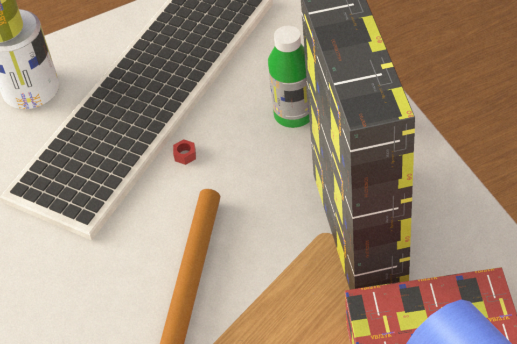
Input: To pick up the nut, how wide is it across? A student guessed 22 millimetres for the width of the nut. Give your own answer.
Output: 26 millimetres
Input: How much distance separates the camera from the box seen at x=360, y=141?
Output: 946 millimetres
